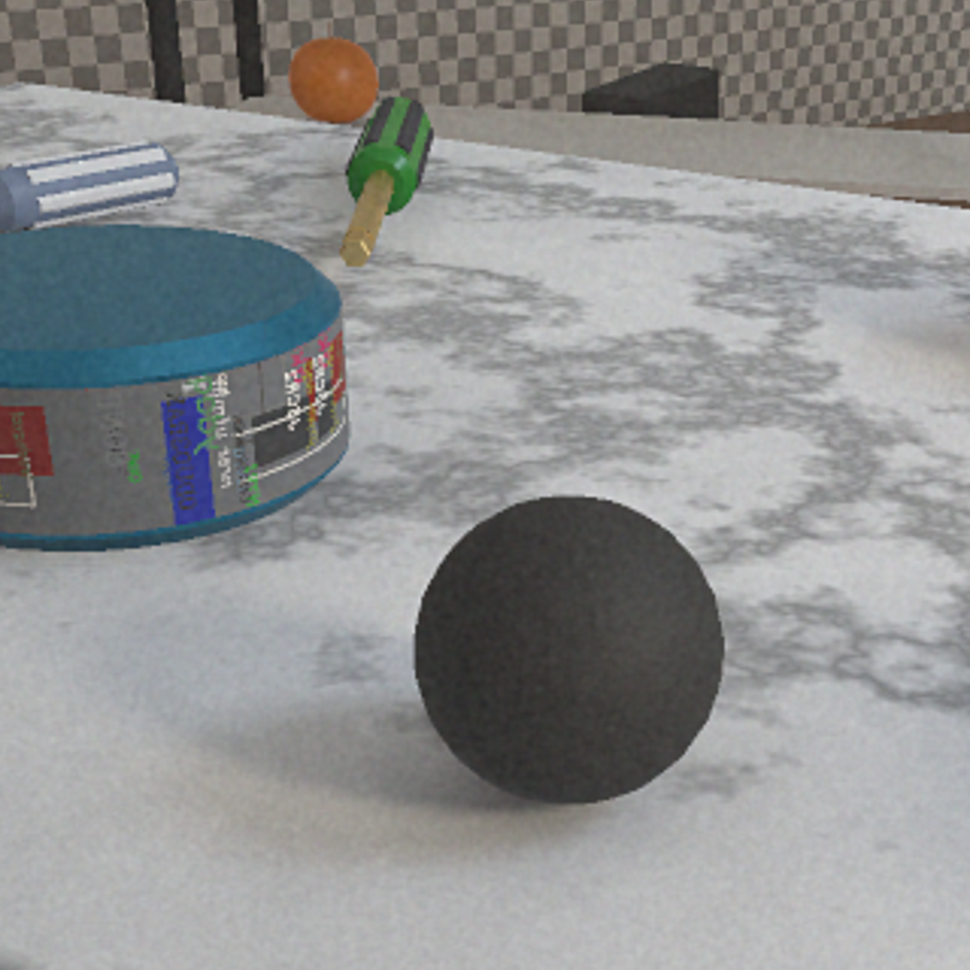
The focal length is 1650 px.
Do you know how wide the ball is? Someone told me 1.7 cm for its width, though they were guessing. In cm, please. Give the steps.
Depth ≈ 20.4 cm
Edge pixels: (416, 651), (722, 651)
Size in the image = 722 - 416 = 306 px
Actual size = depth × size in the image / focal length = 20.4 × 306 / 1650 = 3.8 cm
